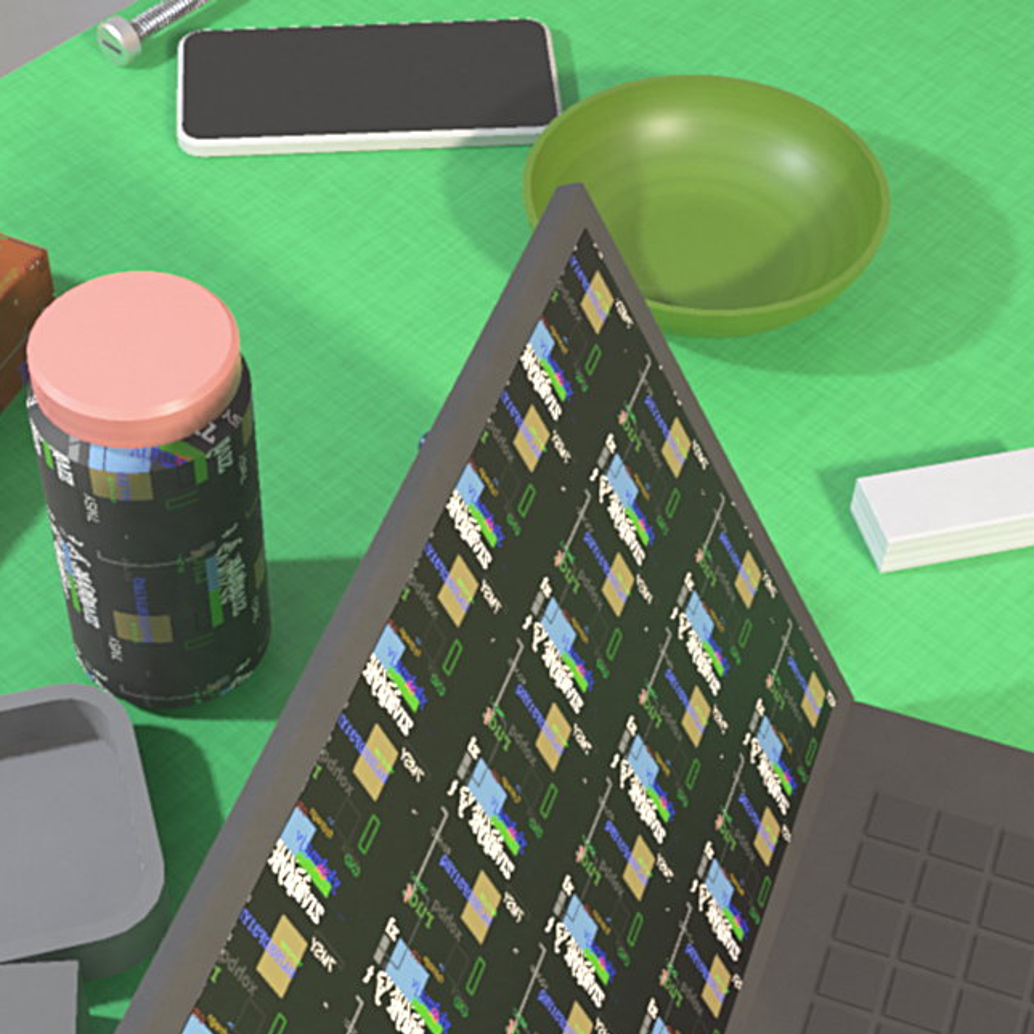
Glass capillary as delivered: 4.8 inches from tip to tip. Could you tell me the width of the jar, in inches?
2.4 inches
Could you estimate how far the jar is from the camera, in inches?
24.2 inches
